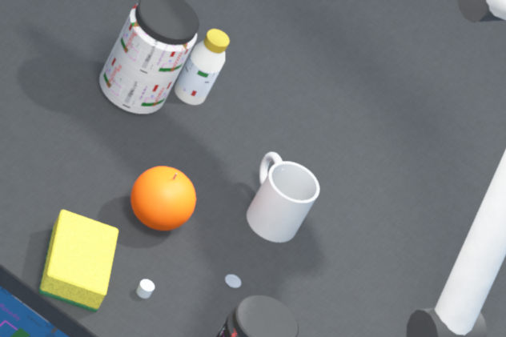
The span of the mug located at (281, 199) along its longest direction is 0.1 m.
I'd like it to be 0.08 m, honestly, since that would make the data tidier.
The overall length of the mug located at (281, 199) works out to 0.1 m.
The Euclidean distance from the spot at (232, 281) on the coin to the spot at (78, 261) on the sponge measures 0.22 m.
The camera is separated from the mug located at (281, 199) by 3.73 m.
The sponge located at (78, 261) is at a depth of 3.57 m.
